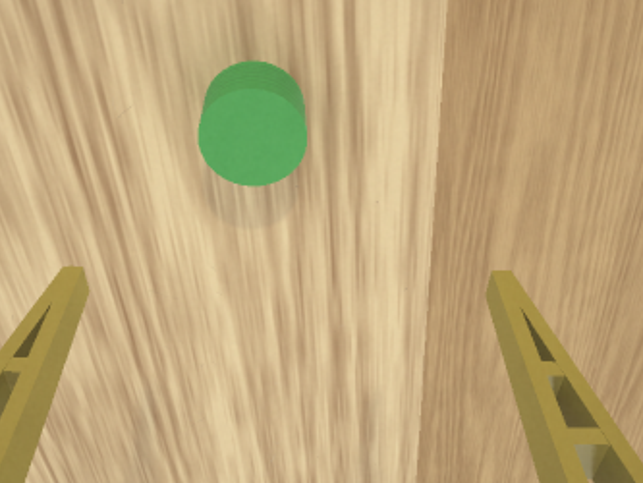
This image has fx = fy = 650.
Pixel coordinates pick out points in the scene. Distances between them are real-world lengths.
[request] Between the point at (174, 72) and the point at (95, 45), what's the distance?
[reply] 2.6 centimeters.
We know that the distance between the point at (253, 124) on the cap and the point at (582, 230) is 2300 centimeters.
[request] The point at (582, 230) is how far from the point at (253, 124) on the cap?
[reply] I think there's been a mix-up: it looks like 95.7 centimeters, not 2300 centimeters.
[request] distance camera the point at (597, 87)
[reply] 90.6 centimeters.
